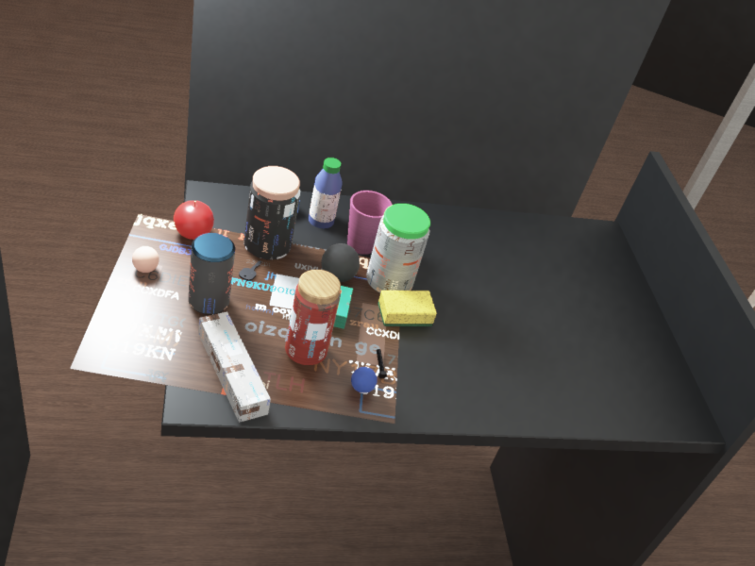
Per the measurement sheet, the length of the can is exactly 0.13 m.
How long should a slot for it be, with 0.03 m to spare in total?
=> That would be 0.16 m.
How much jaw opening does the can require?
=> 0.06 m wide.
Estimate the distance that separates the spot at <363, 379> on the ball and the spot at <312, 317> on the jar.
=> It comes to 0.12 m.
